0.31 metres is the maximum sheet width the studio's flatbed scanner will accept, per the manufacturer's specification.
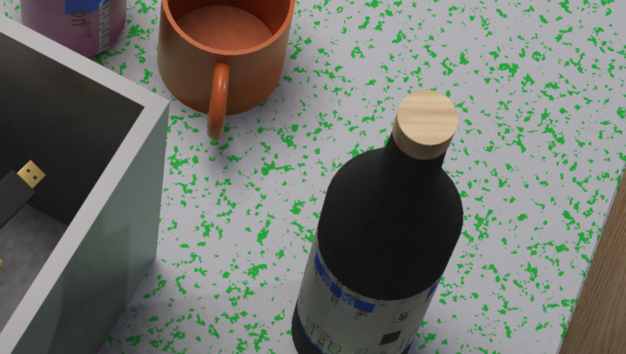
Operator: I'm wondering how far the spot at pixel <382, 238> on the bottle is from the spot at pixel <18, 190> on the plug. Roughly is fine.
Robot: 0.21 metres
